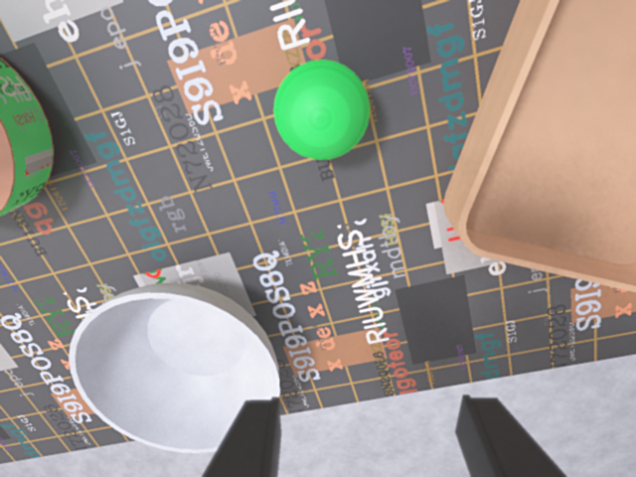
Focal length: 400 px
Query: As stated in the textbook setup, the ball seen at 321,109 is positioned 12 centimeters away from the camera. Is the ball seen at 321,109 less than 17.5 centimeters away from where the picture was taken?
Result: Yep
